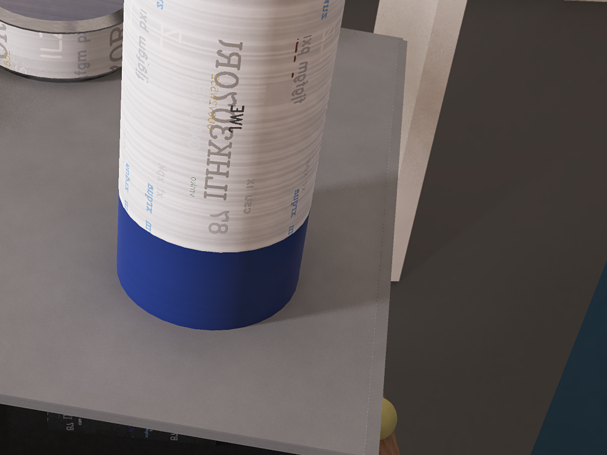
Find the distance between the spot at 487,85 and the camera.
303.4 cm
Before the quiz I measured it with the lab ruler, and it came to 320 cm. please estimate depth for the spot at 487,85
320 cm
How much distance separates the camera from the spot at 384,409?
103 cm
